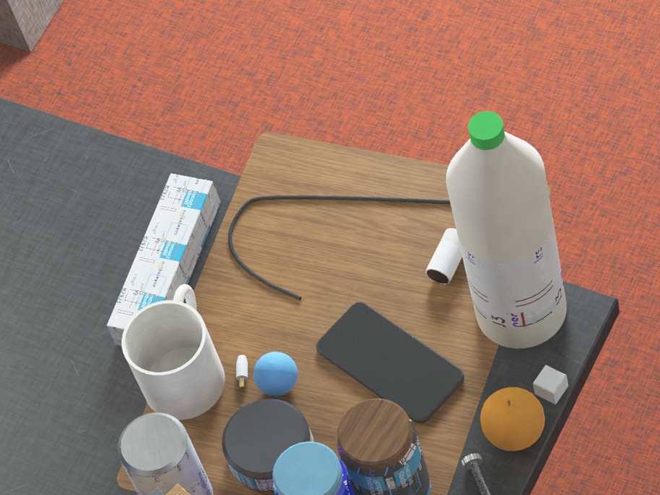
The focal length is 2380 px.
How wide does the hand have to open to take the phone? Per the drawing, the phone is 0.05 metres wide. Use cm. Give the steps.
Actual size: about 5.0 cm (your figure)
Answer: 5.0 cm
